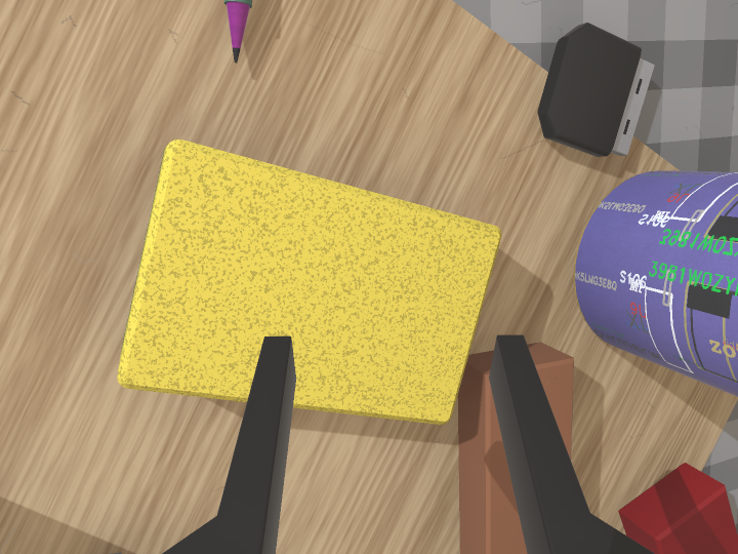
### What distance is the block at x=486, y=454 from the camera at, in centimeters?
20.9 centimetres.

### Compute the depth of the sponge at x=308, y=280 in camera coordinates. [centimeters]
16.8 centimetres.

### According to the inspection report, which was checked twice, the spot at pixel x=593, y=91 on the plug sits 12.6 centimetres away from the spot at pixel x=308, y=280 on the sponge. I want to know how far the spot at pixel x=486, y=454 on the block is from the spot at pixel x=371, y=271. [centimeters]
8.4 centimetres.

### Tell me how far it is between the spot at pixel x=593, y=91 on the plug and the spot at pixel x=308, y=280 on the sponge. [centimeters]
12.6 centimetres.

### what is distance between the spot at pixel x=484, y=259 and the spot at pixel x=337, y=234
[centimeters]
4.9 centimetres.

